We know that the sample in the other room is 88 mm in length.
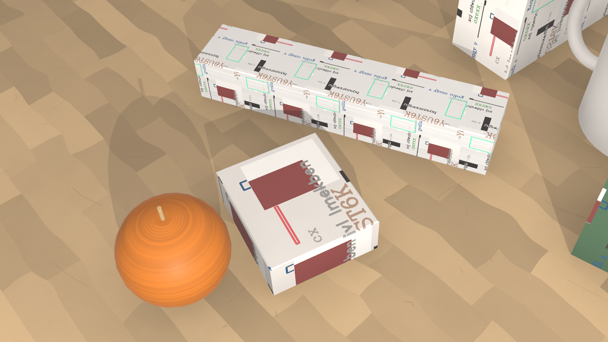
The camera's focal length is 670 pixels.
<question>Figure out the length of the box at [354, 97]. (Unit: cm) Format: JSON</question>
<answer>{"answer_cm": 21.9}</answer>
